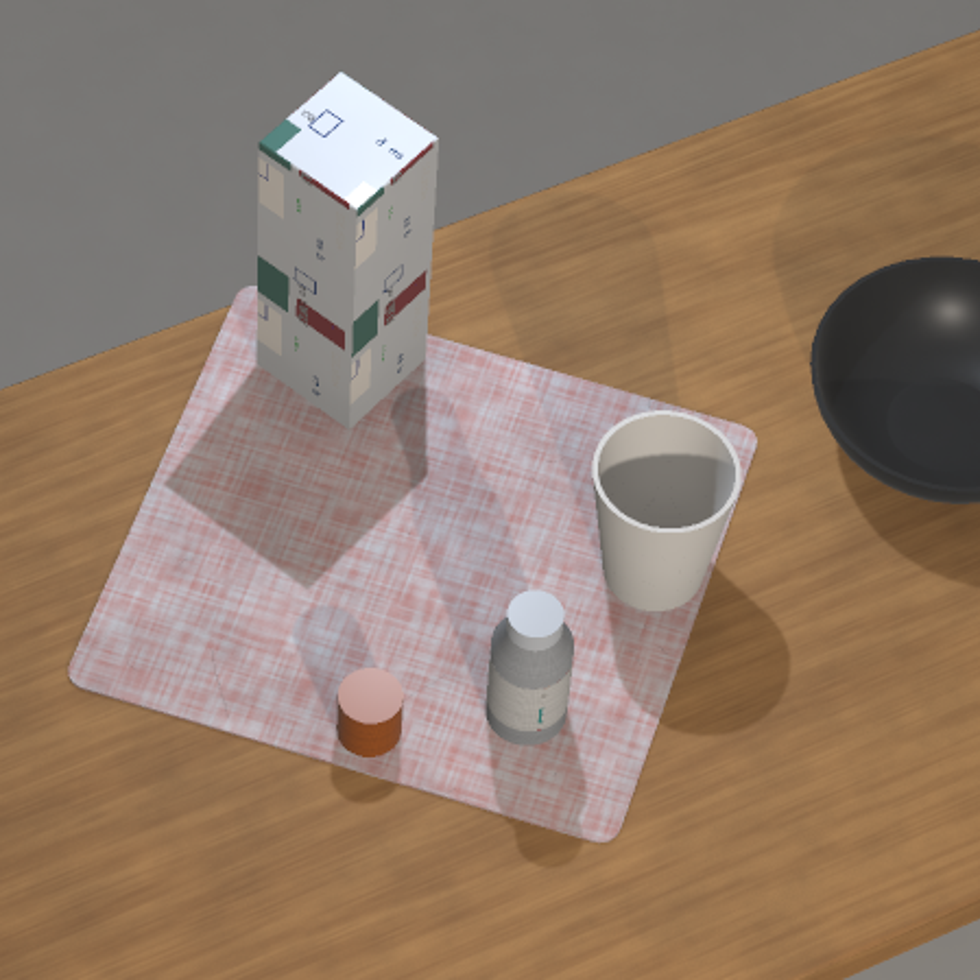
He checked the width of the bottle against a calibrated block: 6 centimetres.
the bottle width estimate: 6 centimetres
